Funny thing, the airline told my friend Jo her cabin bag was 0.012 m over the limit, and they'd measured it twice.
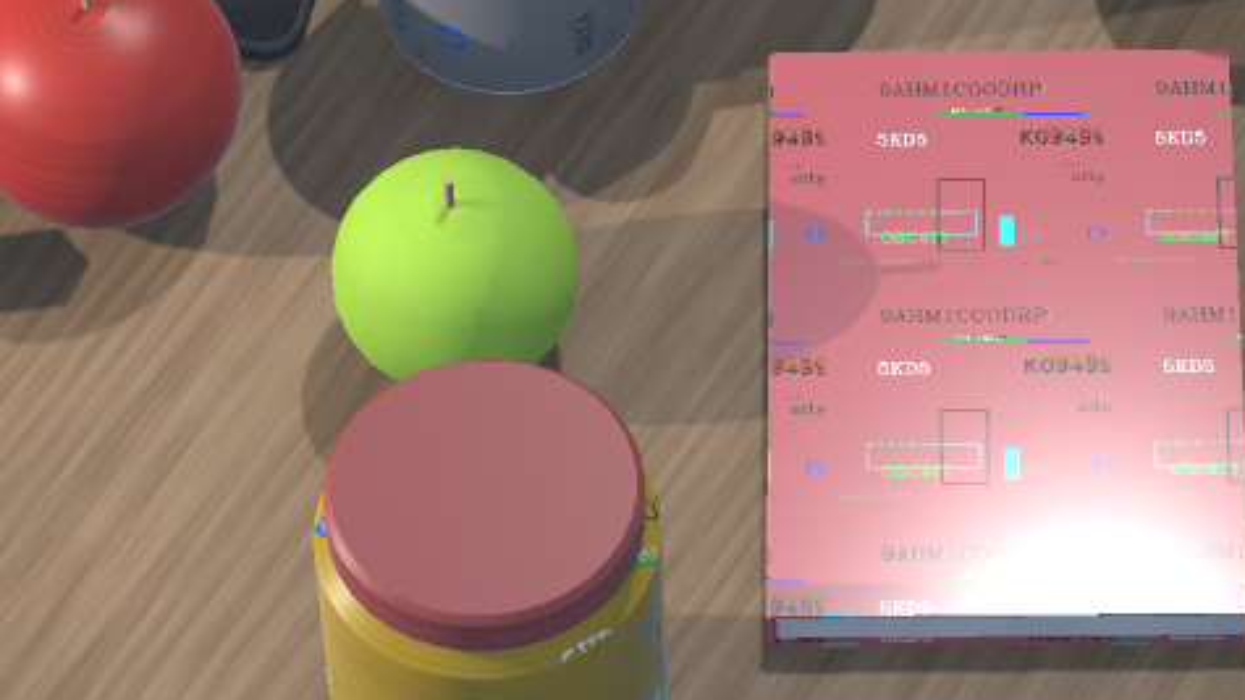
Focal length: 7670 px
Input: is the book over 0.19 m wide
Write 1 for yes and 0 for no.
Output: 0
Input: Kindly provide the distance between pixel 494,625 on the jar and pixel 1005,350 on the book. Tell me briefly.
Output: 0.23 m or so.
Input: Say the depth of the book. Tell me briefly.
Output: 2.06 m, roughly.
